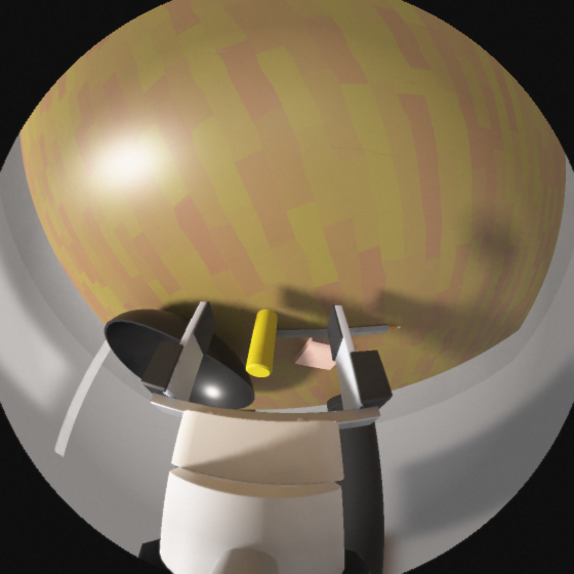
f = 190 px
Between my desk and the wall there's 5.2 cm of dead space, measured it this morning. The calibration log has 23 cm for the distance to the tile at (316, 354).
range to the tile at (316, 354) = 23 cm
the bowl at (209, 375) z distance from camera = 27.7 cm
